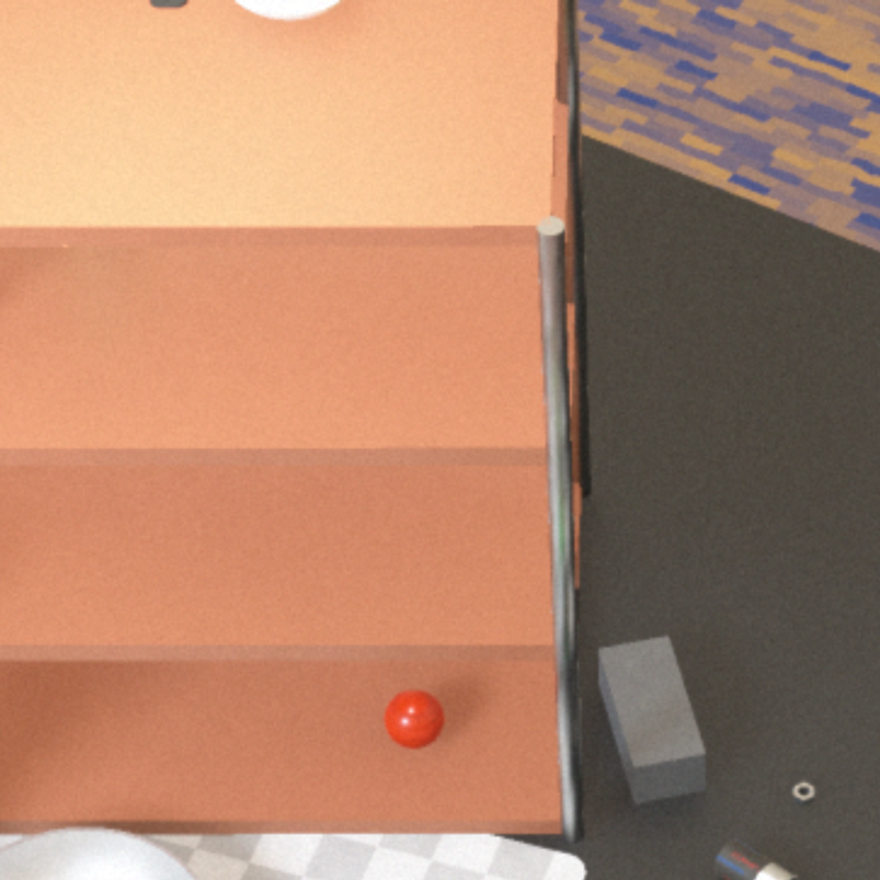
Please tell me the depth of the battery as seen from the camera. 2.47 m
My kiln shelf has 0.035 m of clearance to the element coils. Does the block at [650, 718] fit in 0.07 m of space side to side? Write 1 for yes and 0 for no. 1
